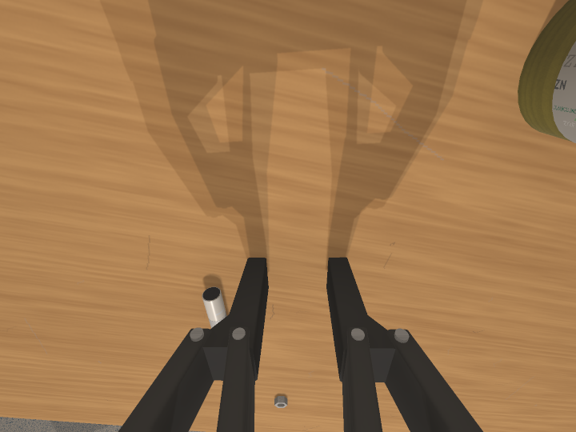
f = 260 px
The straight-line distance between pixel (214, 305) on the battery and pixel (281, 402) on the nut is 134 millimetres.
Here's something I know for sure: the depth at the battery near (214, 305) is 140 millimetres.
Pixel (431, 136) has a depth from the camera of 103 millimetres.
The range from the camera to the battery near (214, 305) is 140 millimetres.
